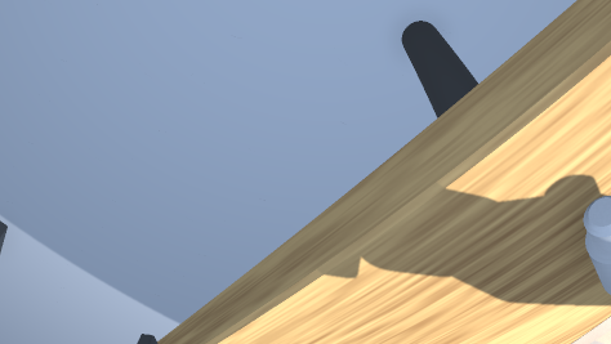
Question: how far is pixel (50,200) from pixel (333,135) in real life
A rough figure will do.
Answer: About 1 metre

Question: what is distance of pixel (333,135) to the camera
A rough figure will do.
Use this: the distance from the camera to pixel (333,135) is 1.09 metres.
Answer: 1.09 metres

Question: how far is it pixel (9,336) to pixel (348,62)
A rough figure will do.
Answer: About 2.51 metres

